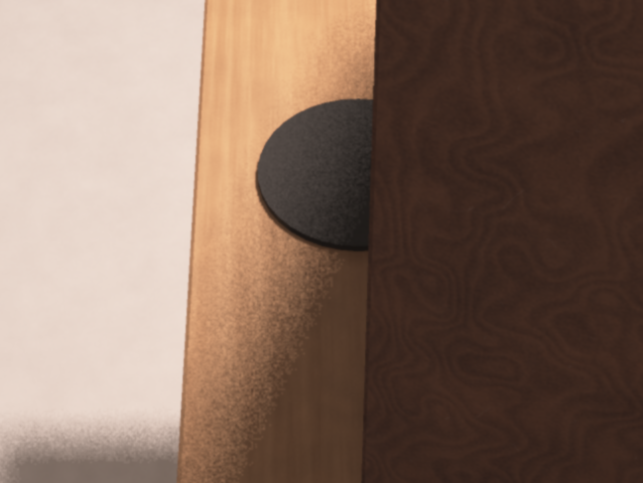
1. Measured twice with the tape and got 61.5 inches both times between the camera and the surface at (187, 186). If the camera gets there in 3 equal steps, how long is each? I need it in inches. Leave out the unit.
20.5
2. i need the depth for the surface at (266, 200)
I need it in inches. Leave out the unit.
27.3
